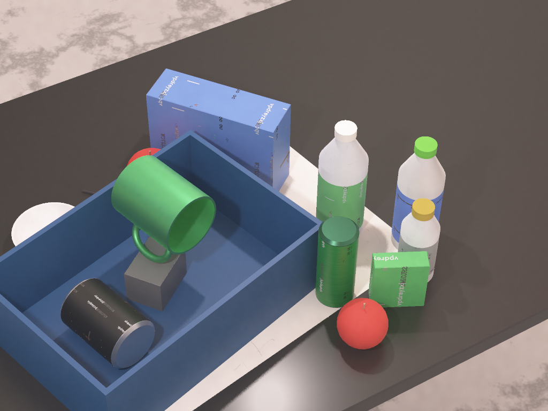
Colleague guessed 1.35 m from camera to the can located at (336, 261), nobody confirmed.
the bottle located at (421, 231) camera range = 1.62 m.
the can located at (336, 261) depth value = 1.59 m.
